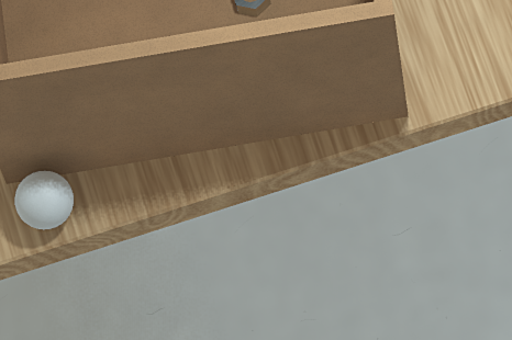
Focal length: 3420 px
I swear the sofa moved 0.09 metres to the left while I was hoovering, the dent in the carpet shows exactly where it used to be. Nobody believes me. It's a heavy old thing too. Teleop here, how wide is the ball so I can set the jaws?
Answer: Close to 0.04 metres.
